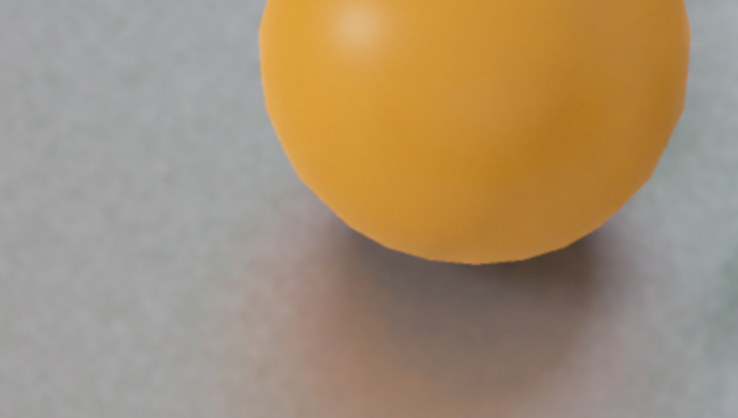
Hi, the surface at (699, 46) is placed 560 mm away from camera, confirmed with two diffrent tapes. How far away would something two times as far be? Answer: 1120 mm
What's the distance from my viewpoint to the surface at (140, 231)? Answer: 518 mm
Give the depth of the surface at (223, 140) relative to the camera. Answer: 538 mm
